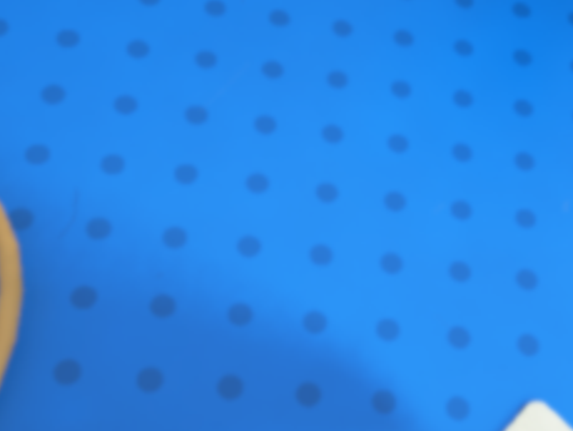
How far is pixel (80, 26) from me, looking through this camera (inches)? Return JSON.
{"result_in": 9.5}
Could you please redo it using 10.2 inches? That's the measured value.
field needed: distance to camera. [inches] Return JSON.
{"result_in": 10.2}
